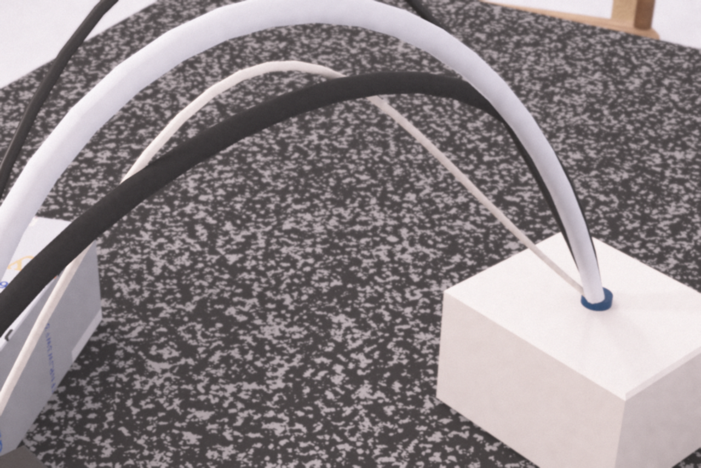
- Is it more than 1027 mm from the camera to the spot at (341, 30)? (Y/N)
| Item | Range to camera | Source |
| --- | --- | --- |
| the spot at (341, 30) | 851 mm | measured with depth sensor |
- N
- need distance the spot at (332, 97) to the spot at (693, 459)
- 239 mm
